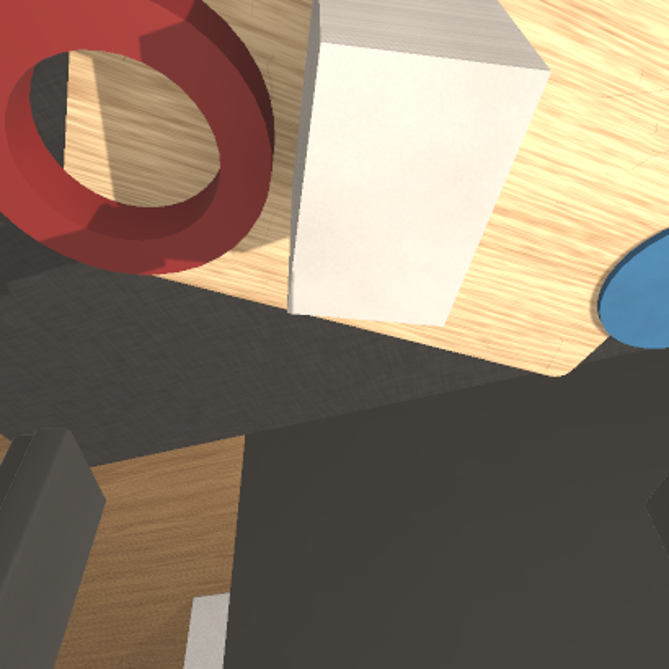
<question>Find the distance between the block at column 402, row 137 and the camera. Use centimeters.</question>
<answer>approx. 13.8 cm</answer>
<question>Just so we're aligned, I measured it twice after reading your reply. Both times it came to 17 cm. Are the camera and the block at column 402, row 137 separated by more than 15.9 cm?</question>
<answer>yes</answer>
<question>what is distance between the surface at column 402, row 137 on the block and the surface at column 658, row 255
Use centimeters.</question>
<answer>approx. 23.2 cm</answer>
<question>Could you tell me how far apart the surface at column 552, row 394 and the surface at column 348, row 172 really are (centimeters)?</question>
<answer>approx. 74 cm</answer>
